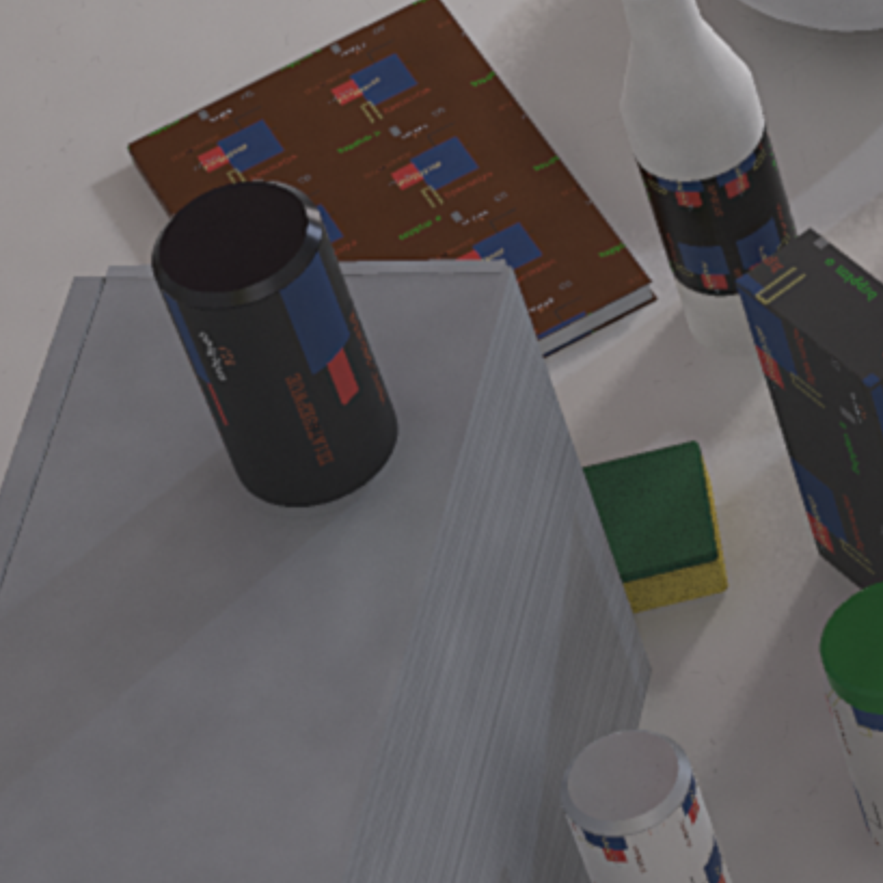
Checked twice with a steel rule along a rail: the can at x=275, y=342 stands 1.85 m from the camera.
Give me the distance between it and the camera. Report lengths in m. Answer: 1.85 m
